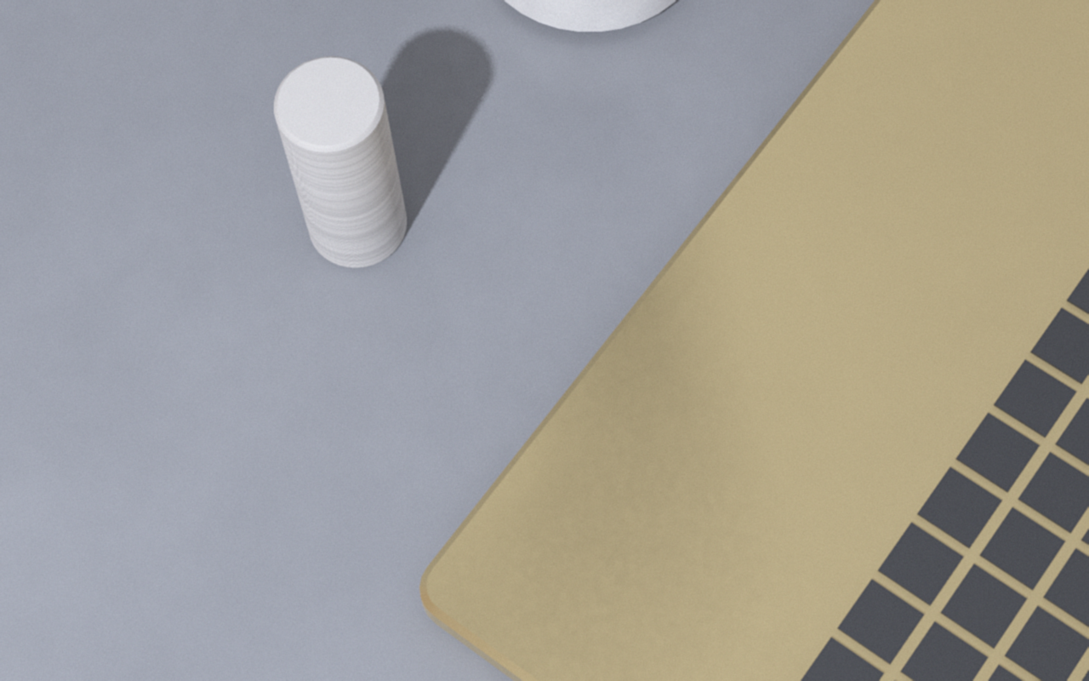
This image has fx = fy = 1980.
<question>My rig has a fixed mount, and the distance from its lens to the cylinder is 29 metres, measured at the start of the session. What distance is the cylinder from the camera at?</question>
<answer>I think there's been a mix-up: it looks like 0.507 metres, not 29 metres.</answer>
